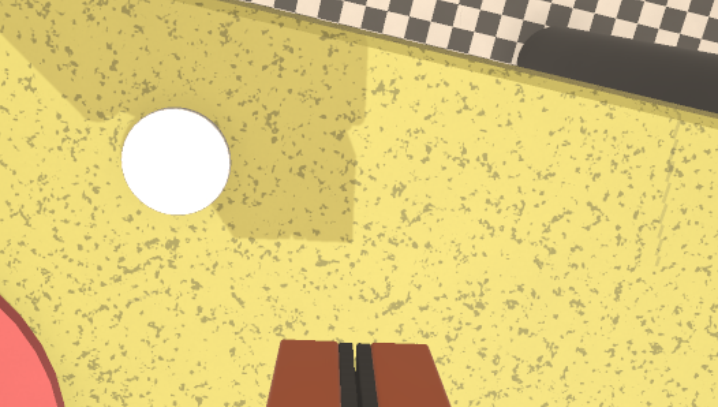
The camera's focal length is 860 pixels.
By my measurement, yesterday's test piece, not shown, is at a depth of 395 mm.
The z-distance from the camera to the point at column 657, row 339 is 191 mm.
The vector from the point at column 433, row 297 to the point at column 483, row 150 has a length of 34 mm.
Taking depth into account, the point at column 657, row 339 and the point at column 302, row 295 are 78 mm apart.
